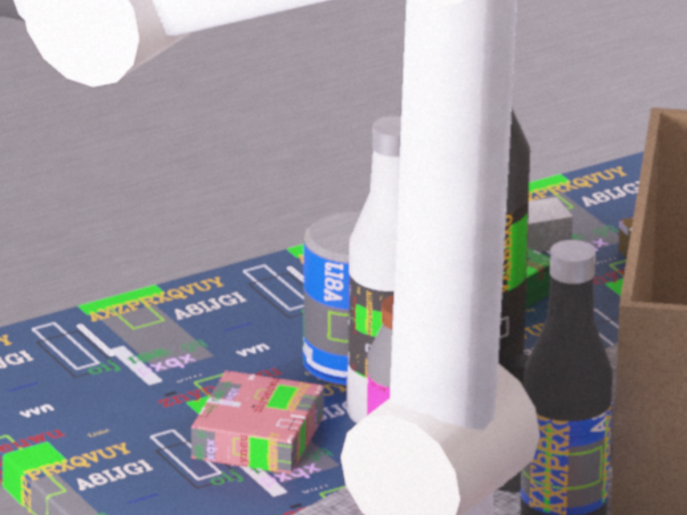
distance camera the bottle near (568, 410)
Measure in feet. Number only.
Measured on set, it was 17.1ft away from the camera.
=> 17.1
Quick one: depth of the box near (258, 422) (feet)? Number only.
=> 17.9
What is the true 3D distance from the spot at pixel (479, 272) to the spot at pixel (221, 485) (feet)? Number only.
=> 1.7
